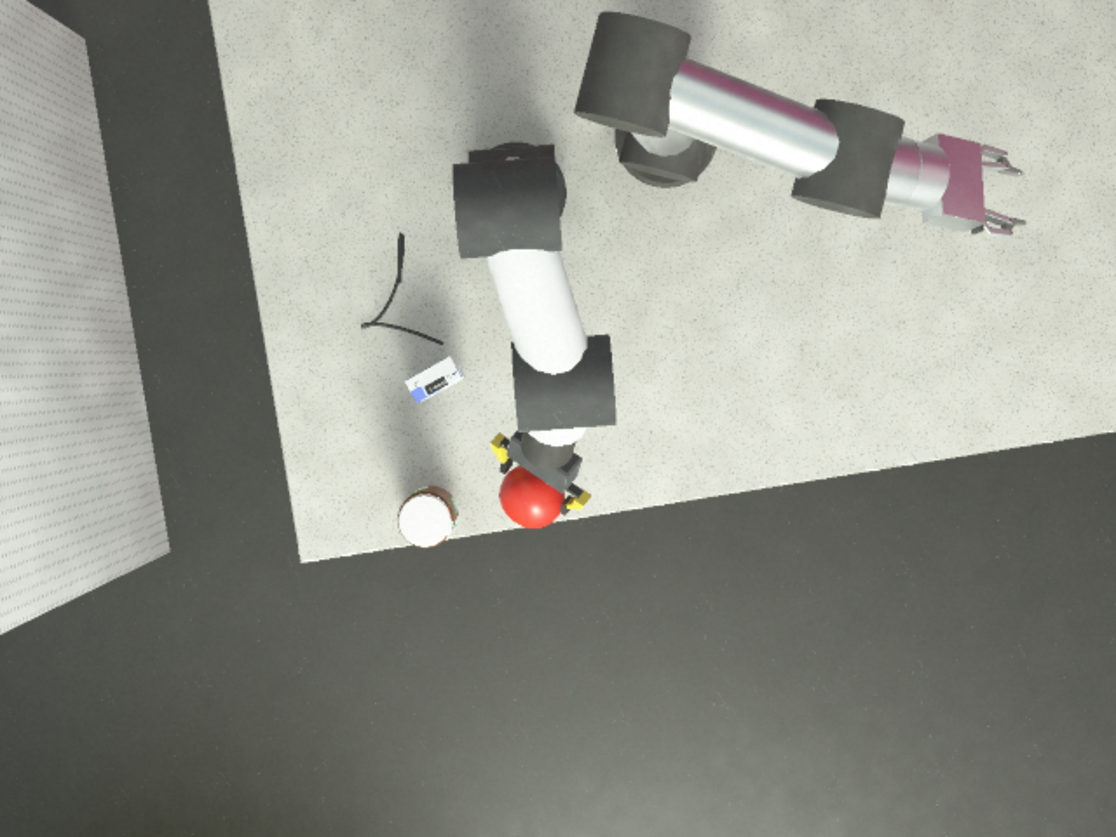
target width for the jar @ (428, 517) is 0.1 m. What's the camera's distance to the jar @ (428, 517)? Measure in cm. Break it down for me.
True span ≈ 7.6 cm
Edges: (407, 537), (450, 494)
Span in pixels = √((450 - 407)² + (537 - 494)²) = 61 px
Focal length ≈ 2350 px
Depth = focal length × true span / span in pixels = 2350 × 7.6 / 61 = 292.8 cm
